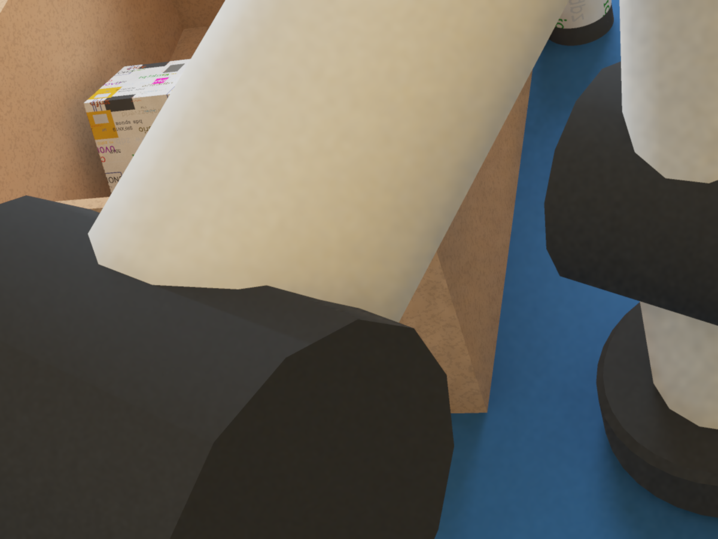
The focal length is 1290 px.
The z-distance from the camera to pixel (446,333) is 65.6 cm.
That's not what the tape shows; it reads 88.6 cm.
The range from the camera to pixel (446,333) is 88.6 cm.
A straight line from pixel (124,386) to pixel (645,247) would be 42.1 cm long.
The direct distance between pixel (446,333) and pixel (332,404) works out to 51.4 cm.
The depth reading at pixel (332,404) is 37.6 cm.
